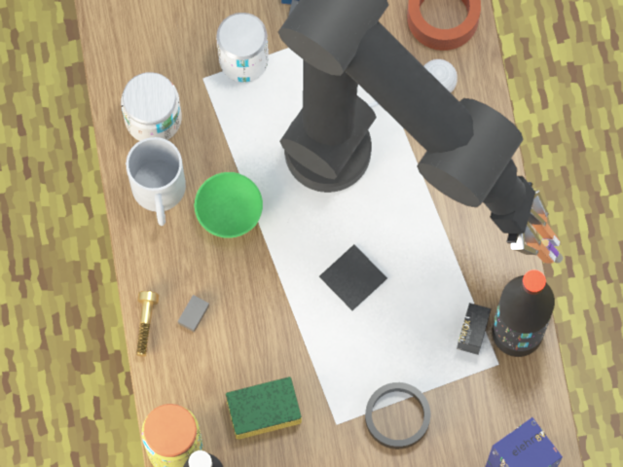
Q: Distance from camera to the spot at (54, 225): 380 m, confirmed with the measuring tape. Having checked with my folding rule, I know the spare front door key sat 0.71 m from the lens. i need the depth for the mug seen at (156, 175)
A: That's 3.79 m.
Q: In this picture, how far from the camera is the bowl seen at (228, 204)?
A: The camera is 3.77 m from the bowl seen at (228, 204).
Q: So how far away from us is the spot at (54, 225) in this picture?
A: About 4.66 m, going by the photo. Is 380 m a typo?
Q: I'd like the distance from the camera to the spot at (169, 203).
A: Roughly 3.75 m.
